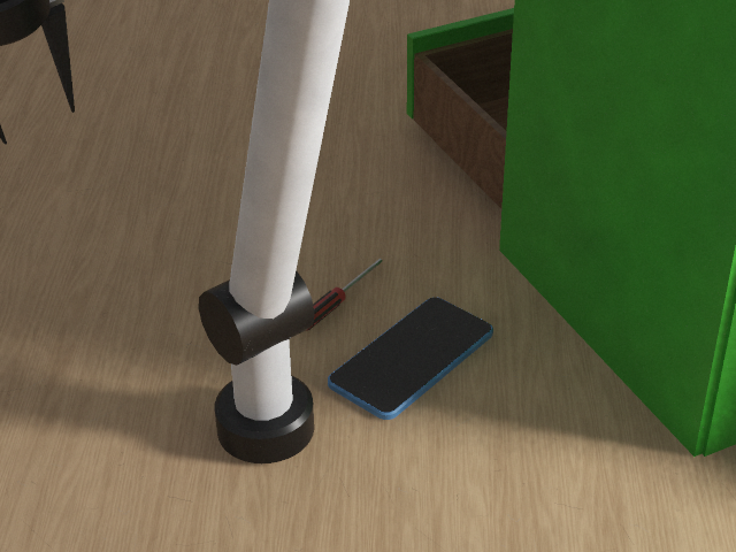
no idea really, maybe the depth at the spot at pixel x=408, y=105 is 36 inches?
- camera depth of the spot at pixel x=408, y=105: 56.1 inches
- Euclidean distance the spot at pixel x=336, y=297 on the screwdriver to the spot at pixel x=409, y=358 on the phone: 3.9 inches
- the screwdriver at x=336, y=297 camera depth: 47.2 inches
